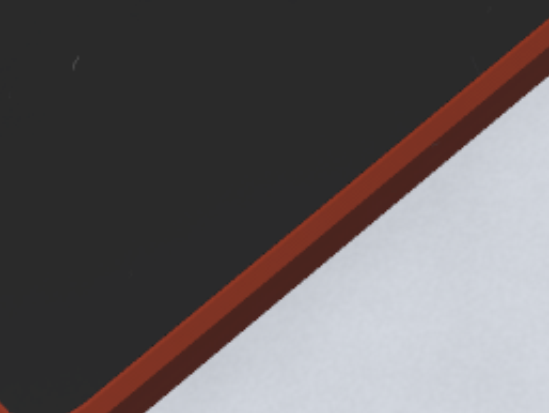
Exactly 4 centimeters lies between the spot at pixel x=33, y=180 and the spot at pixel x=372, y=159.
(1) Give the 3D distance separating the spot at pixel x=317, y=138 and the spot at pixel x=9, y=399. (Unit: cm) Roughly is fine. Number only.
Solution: 4
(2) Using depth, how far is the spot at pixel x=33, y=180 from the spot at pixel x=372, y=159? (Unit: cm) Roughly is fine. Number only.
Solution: 4
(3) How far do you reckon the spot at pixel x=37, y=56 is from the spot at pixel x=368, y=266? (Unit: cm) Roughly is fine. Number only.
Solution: 5
